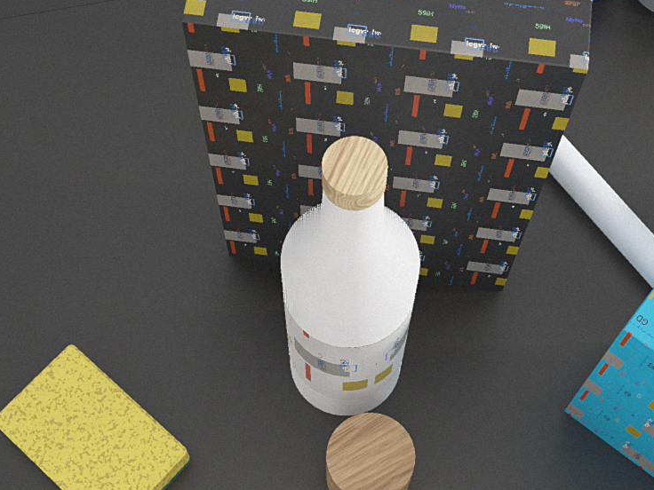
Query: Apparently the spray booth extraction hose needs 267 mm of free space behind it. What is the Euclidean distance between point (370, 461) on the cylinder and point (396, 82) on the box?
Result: approximately 254 mm
